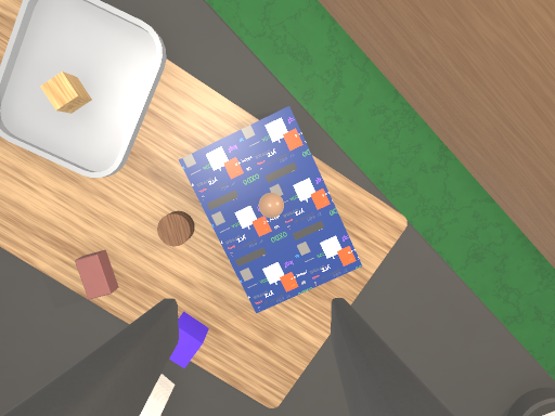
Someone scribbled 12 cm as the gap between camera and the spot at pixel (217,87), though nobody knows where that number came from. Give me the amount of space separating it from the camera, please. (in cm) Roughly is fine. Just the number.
41
